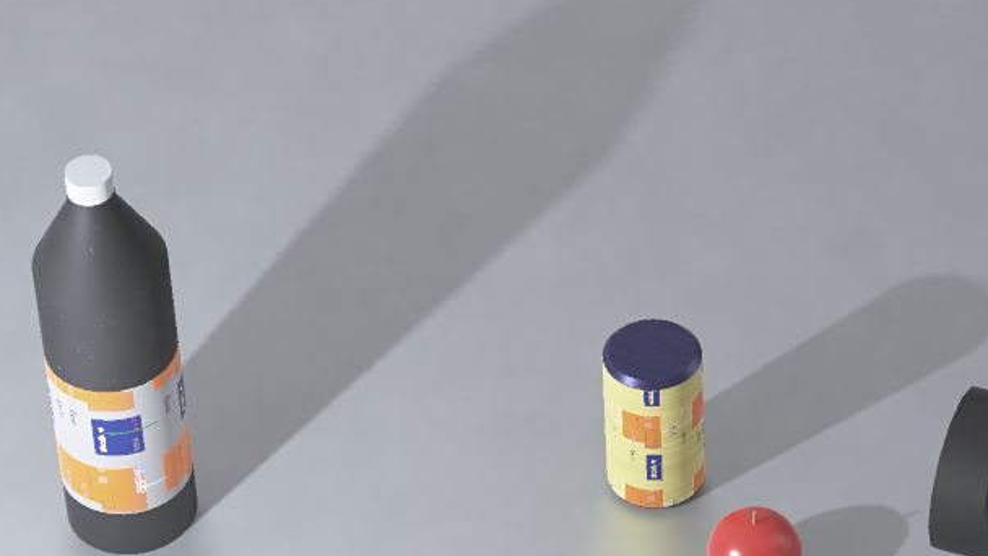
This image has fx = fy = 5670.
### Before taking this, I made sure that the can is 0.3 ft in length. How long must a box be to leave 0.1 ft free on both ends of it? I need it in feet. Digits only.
0.5

